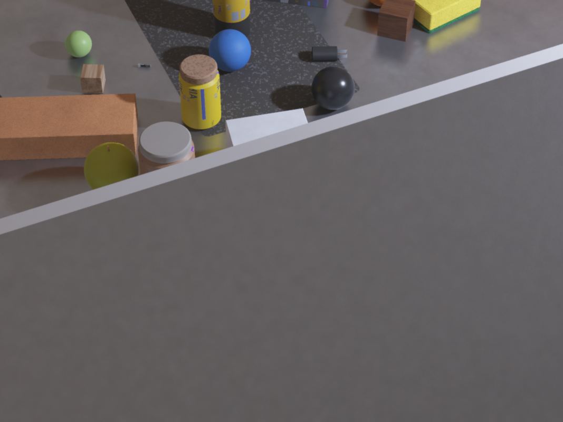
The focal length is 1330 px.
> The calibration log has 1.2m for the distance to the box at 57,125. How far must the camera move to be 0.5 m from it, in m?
0.7
